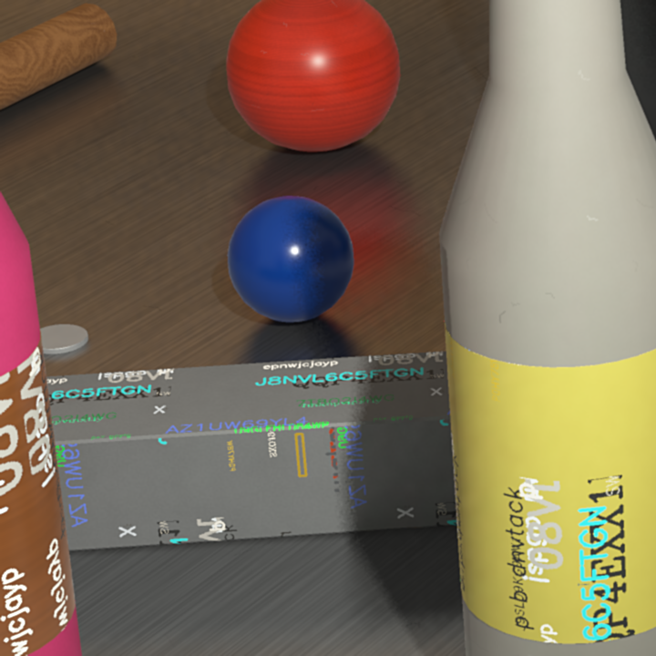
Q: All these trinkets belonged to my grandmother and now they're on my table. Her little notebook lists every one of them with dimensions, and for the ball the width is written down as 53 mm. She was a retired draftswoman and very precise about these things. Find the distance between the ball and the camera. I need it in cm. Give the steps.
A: True size = 5.3 cm (from the question)
Endpoints: (228, 258), (353, 258)
Size in pixels = 353 - 228 = 125 px
Focal length ≈ 2840 px
Depth = focal length · true size / size in pixels = 2840 · 5.3 / 125 = 120.4 cm
